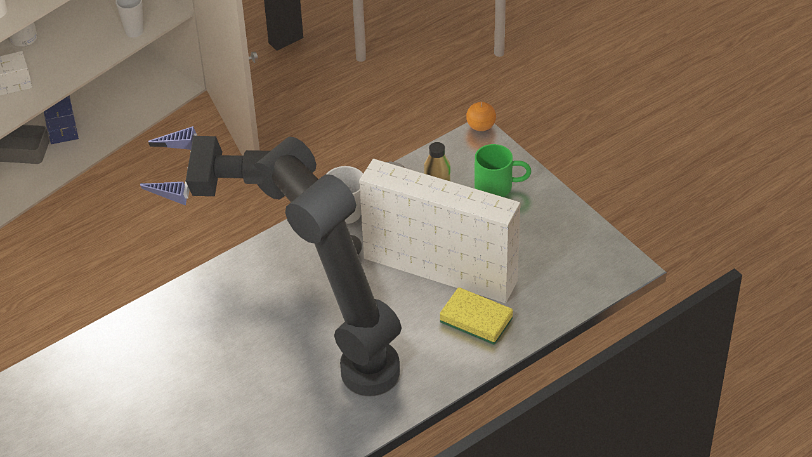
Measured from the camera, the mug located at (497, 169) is 3.26 m away.
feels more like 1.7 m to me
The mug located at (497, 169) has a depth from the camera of 3.26 m.
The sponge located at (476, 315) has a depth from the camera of 3.08 m.
